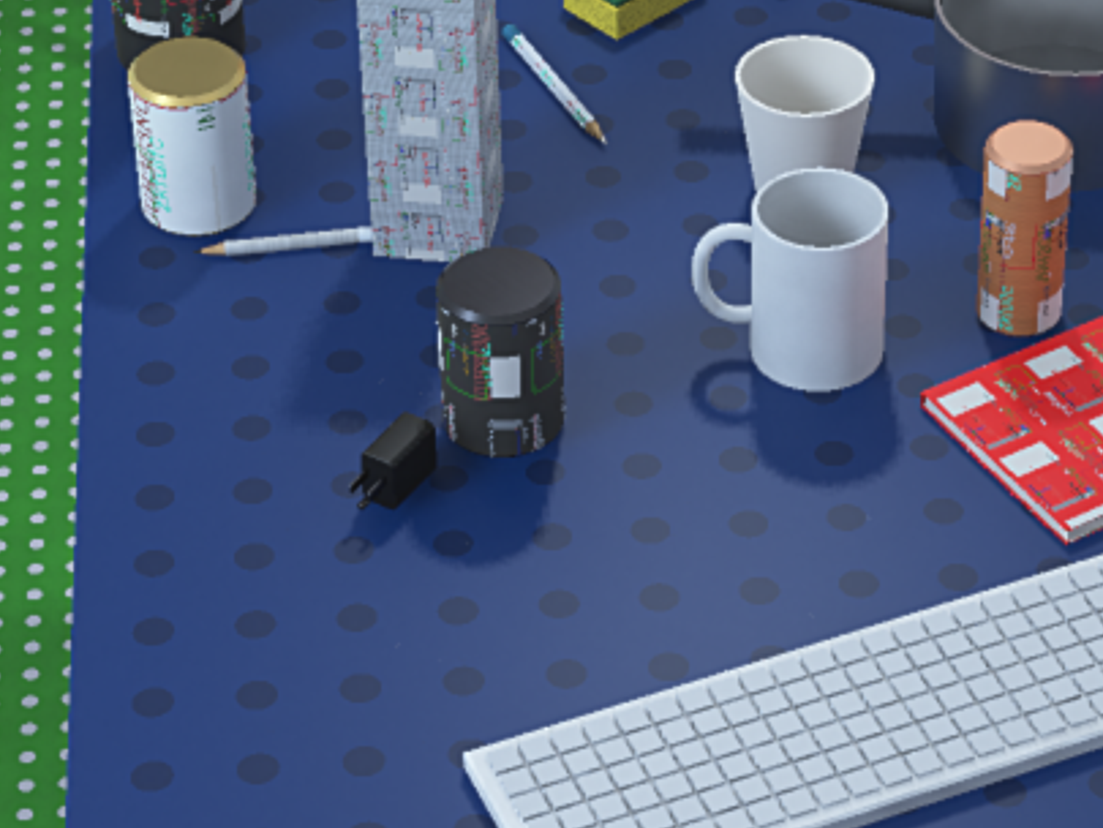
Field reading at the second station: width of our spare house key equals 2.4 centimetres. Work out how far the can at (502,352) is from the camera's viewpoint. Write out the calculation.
True size: about 12.6 cm
Edges: (496, 246), (506, 455)
Size in pixels = sqrt((506 - 496)^2 + (455 - 246)^2) = 209 px
Focal length: about 4040 px
Distance = focal length * true size / size in pixels = 4040 * 12.6 / 209 = 243.6 cm
